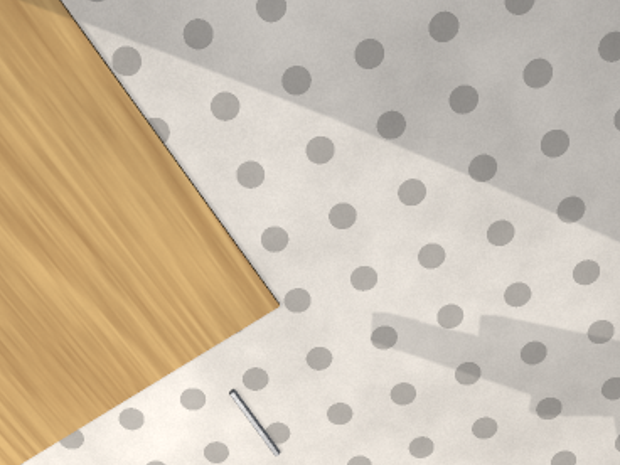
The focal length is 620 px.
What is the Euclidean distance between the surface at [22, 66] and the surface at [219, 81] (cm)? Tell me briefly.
Approximately 6.5 cm.
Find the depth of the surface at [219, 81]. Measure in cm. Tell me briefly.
It's 20.2 cm away.
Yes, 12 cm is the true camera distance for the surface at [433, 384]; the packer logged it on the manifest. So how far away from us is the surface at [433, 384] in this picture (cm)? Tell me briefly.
Depth: 12 cm.
